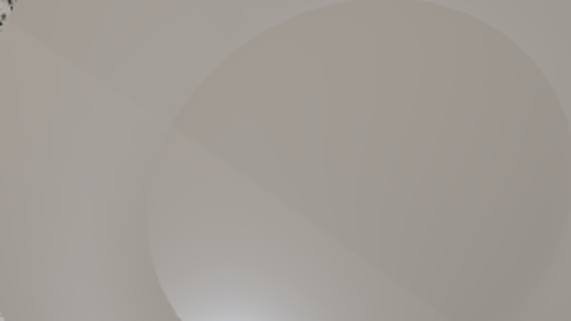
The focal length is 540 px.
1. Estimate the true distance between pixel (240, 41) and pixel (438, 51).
That's roughly 64 mm.
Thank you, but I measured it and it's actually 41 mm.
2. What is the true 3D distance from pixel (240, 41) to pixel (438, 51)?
I'll go with the given 41 mm.
